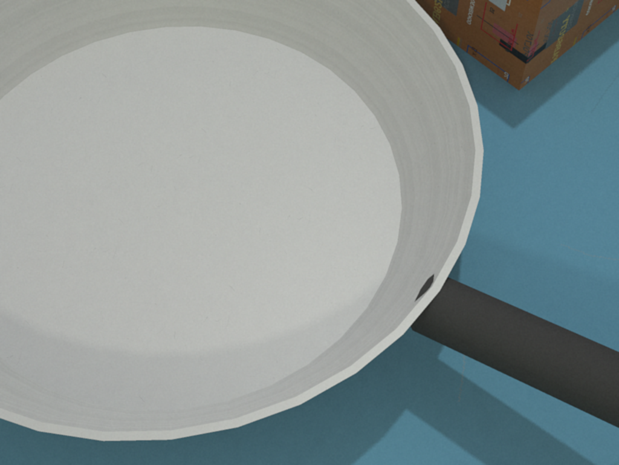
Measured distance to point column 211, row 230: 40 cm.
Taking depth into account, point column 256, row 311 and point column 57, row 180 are 10.2 cm apart.
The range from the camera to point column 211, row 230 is 40 cm.
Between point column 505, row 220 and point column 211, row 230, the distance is 11.7 cm.
